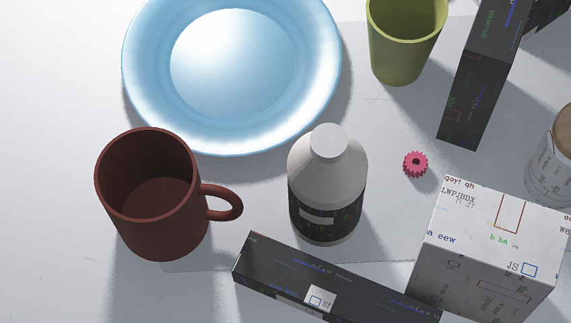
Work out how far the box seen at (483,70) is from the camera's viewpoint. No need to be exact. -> 0.78 m
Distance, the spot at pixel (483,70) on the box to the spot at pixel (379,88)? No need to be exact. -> 0.18 m
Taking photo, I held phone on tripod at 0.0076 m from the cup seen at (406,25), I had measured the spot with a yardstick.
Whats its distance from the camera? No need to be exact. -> I think there's been a mix-up: it looks like 0.94 m, not 0.0076 m.
